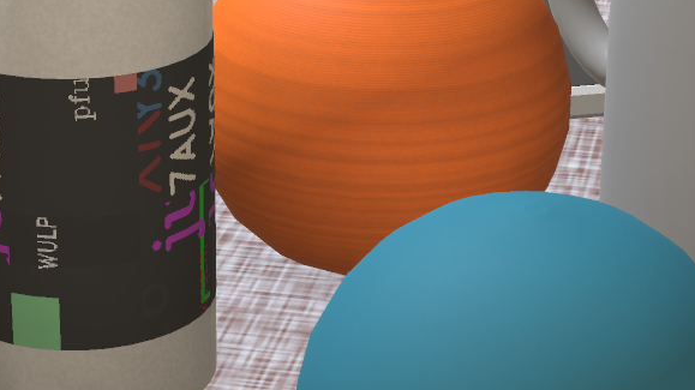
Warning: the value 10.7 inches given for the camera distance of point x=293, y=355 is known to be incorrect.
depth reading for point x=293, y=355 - 16.1 inches
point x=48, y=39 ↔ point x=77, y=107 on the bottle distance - 0.5 inches
